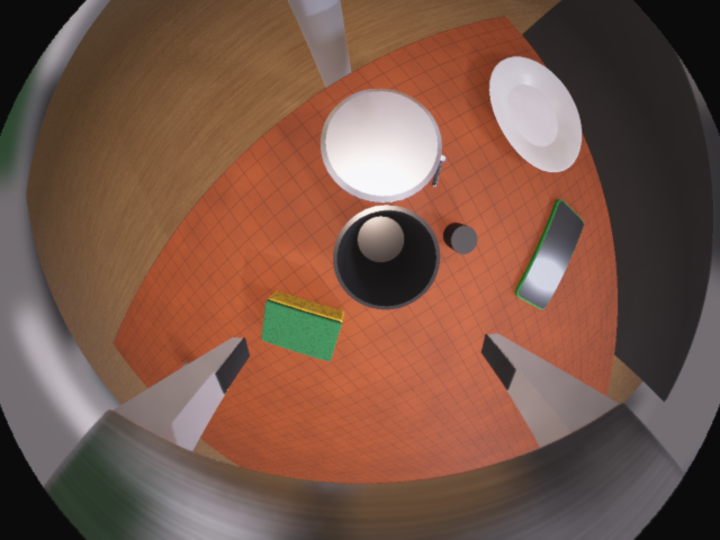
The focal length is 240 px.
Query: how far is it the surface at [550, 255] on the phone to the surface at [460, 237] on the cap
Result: ~0.15 m.
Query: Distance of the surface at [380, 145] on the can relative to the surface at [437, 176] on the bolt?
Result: ~0.12 m.
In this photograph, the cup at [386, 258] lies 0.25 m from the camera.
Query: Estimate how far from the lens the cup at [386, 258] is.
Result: 0.25 m.
